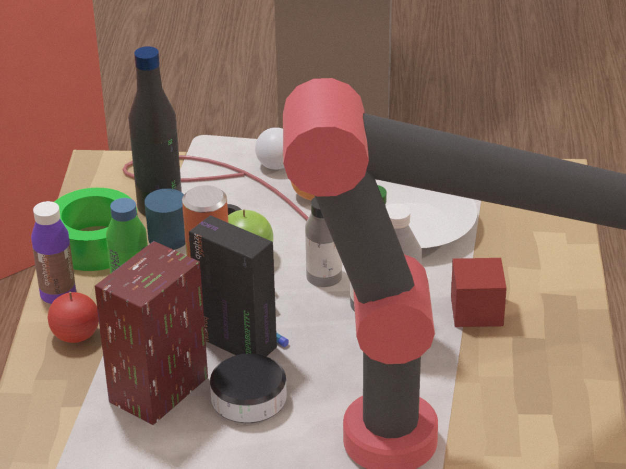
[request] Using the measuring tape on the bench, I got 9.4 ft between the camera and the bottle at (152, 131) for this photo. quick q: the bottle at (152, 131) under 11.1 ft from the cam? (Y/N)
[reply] Y.
